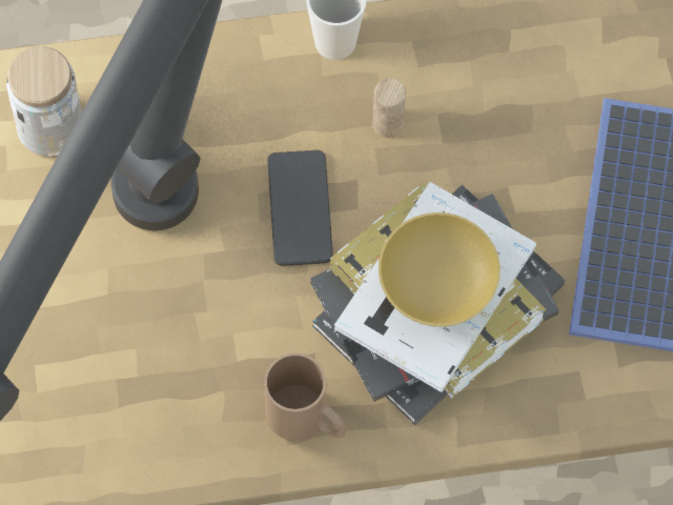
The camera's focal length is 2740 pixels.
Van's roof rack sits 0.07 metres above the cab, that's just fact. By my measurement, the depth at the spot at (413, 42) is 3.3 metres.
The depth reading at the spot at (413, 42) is 3.3 metres.
